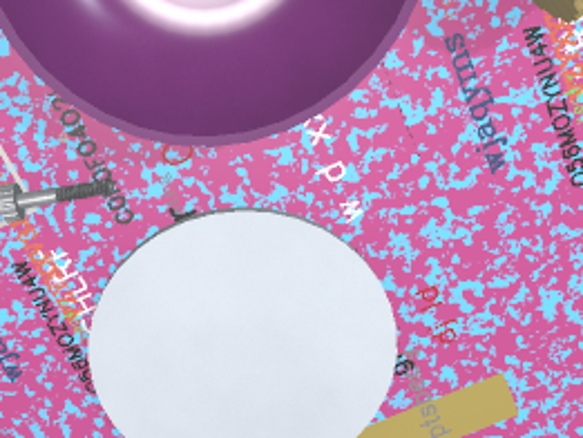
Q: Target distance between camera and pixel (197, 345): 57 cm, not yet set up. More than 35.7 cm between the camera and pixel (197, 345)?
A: no
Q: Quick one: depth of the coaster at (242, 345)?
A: 25.4 cm
